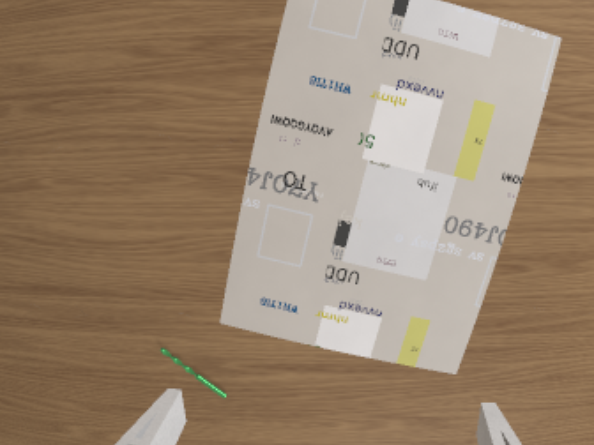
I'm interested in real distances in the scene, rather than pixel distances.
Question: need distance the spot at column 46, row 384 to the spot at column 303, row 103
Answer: Roughly 0.379 m in a straight line.

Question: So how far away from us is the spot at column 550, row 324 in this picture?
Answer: Maybe 0.443 m.

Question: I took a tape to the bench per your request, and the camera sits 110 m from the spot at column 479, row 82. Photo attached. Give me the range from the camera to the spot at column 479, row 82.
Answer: 110 m can't be right. It looks like about 0.393 m.

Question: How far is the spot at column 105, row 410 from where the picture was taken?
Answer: Its depth is about 0.516 m.

